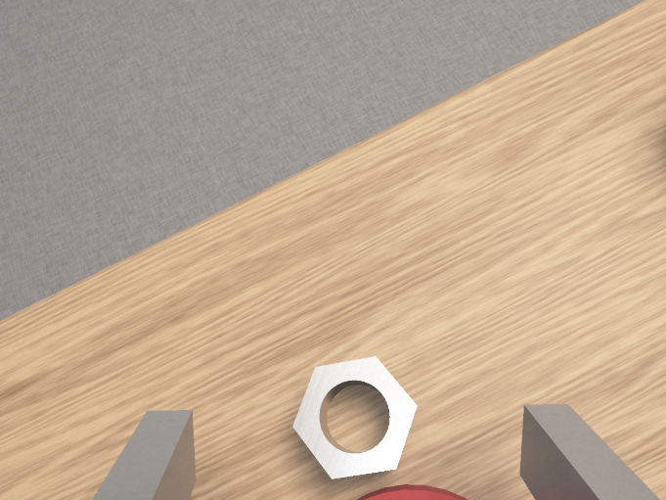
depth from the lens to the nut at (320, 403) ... 6.9 in.
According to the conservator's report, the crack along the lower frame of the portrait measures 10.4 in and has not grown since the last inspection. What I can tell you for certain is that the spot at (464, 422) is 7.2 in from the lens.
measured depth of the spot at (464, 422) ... 7.2 in.
